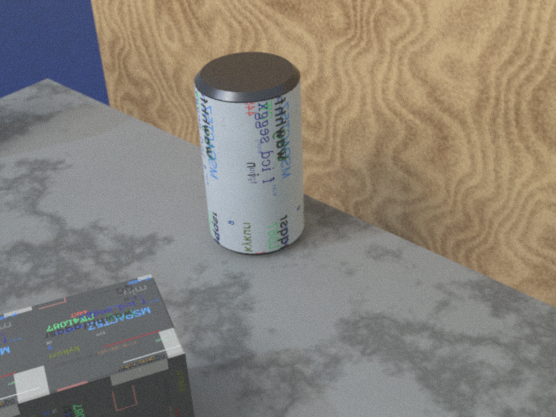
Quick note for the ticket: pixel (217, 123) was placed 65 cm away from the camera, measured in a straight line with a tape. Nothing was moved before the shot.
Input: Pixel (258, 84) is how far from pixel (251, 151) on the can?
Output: I get 5.5 cm.
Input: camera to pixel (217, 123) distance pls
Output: It's 65 cm away.
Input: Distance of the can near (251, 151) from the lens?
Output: 65.7 cm.
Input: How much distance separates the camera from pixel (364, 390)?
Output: The camera is 59 cm from pixel (364, 390).
